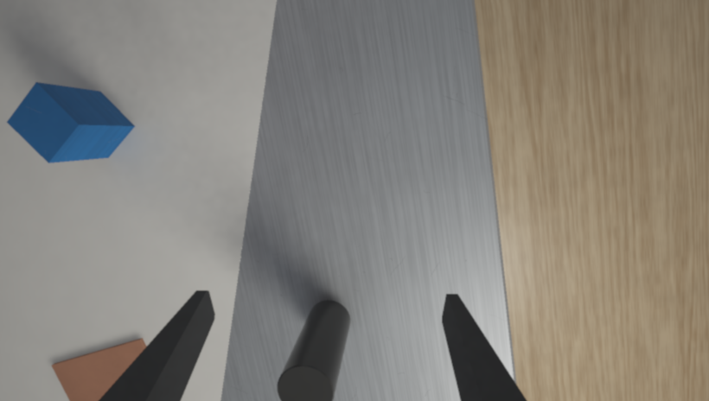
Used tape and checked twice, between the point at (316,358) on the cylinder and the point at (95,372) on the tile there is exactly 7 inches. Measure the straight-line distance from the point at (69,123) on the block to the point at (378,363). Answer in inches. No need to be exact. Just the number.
8
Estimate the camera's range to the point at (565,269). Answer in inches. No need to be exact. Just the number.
28
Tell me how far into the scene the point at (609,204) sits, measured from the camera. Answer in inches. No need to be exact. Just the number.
27
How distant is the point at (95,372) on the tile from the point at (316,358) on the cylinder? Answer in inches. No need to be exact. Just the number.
7
